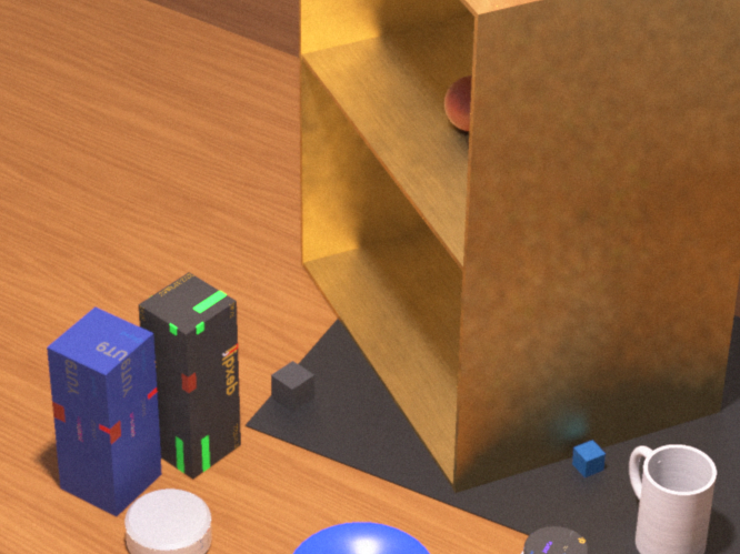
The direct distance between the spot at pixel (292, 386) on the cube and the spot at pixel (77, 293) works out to 0.32 m.
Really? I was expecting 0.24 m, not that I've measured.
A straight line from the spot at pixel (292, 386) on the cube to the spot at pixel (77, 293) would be 0.32 m long.
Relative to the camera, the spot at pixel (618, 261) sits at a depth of 2.25 m.
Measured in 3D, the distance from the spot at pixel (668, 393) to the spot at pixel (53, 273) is 0.72 m.
